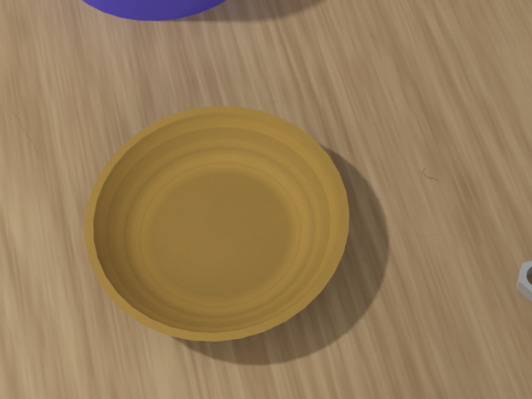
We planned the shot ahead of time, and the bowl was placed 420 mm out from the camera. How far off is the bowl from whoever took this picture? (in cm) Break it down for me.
Depth ~ 42.0 cm (given)
No estimate is needed, so the answer is 42.0 cm.
